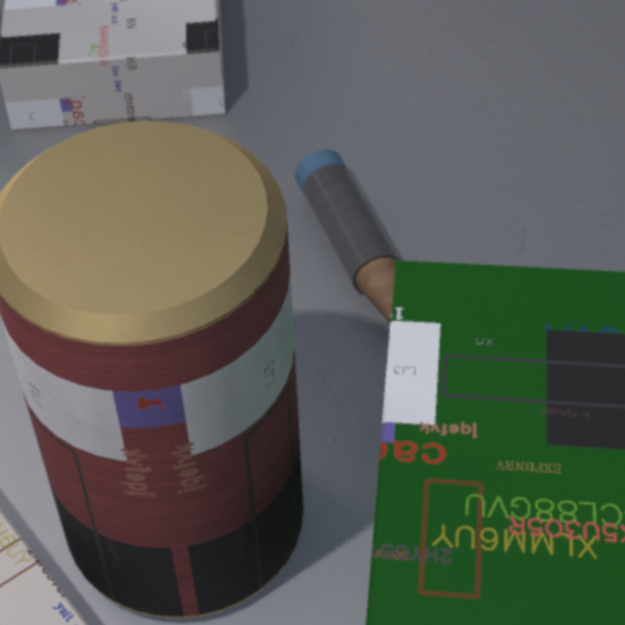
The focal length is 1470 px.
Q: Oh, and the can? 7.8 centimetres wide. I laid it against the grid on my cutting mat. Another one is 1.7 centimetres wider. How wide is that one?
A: It works out to 9.5 centimetres.
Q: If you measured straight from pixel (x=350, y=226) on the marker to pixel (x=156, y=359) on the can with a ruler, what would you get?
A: Straight line: 20.4 centimetres.
